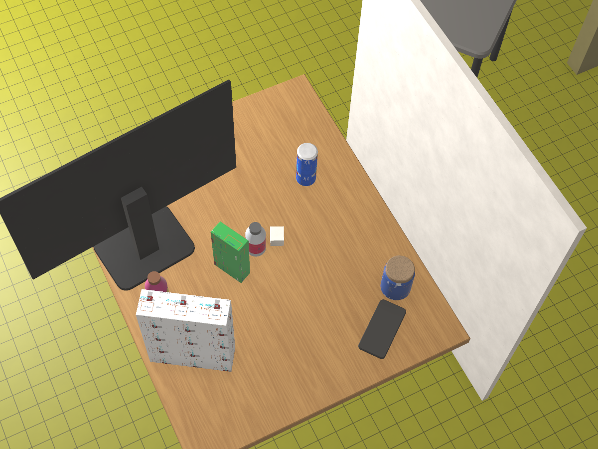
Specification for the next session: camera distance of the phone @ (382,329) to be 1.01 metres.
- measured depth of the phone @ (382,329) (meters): 2.34
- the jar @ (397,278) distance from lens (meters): 2.3
